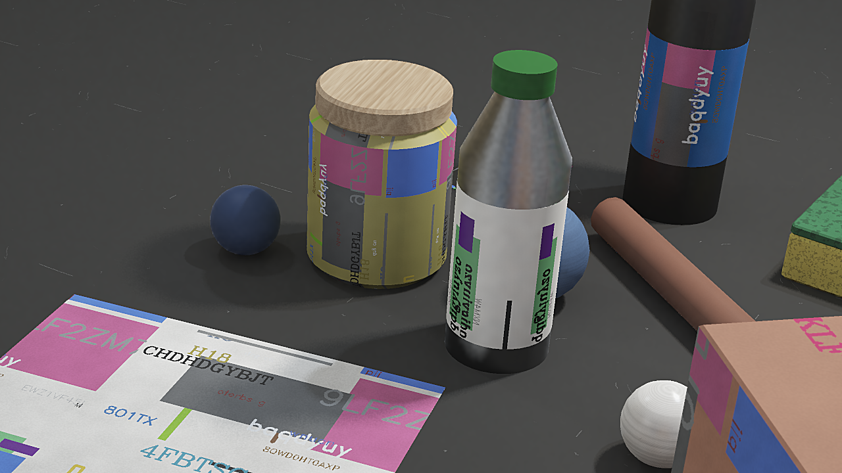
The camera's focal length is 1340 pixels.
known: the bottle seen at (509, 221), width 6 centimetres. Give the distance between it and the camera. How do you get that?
Real size ≈ 6.0 cm (as stated)
Endpoints: (455, 205), (564, 218)
Size in the image = sqrt((564 - 455)^2 + (218 - 205)^2) = 110 px
Depth = focal length * real size / size in the image = 1340 * 6.0 / 110 = 73.1 cm
